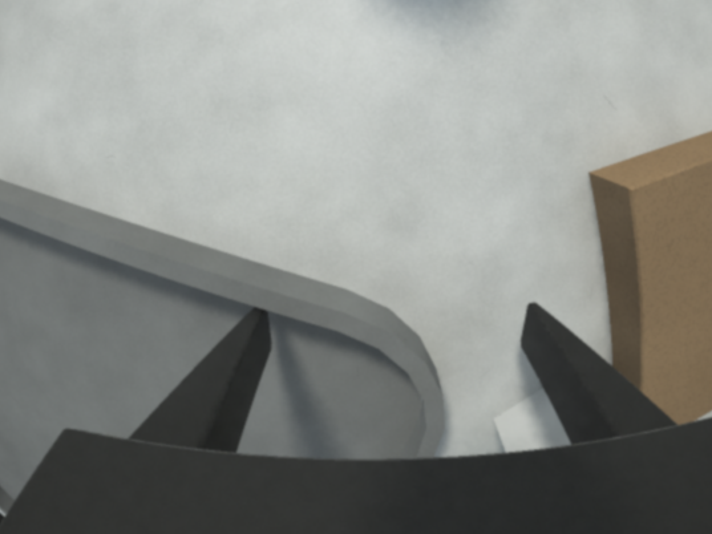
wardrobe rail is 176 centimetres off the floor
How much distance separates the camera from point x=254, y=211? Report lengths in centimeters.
13.6

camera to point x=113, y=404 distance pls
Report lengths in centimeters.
16.7

